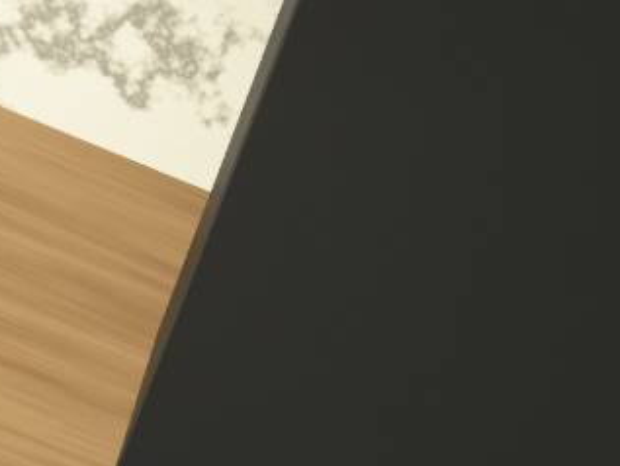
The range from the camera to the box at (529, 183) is 24.2 centimetres.
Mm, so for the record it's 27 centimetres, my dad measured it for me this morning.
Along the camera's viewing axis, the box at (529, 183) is 27 centimetres out.
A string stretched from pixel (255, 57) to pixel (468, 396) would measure 14.6 centimetres.
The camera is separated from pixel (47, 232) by 39 centimetres.
